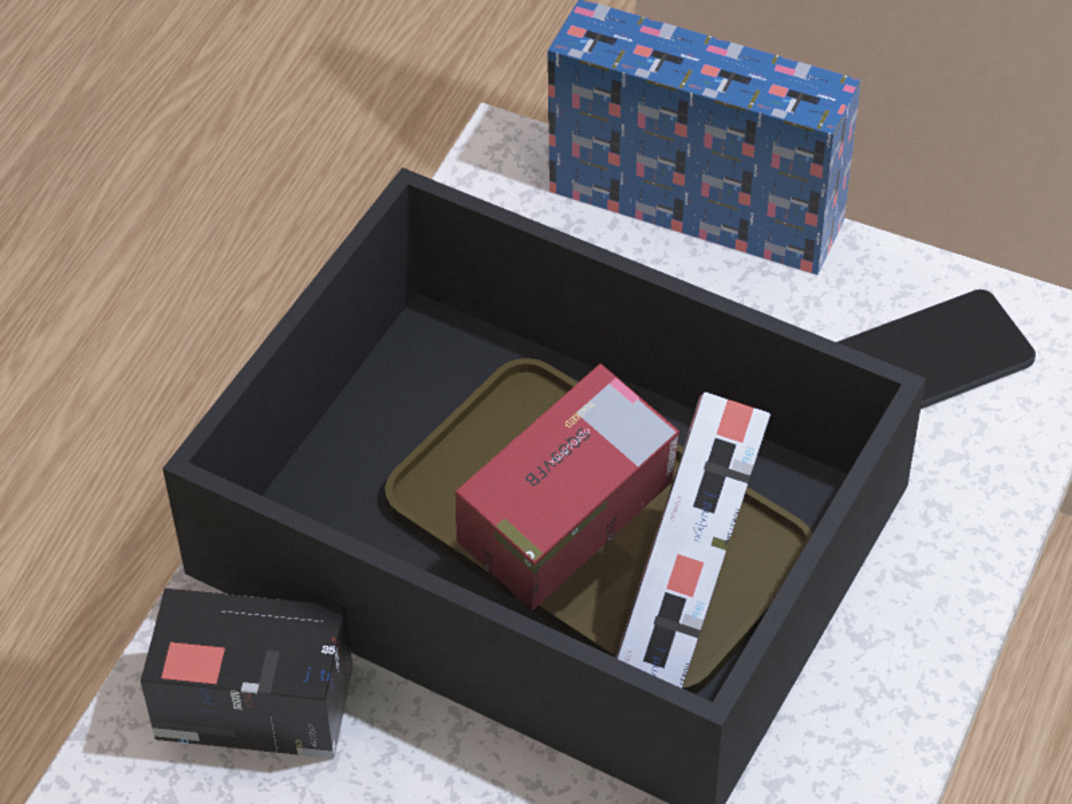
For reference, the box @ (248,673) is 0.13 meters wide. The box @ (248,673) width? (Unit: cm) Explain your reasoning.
Real size ≈ 13.0 cm (given)
So the width is 13.0 cm.
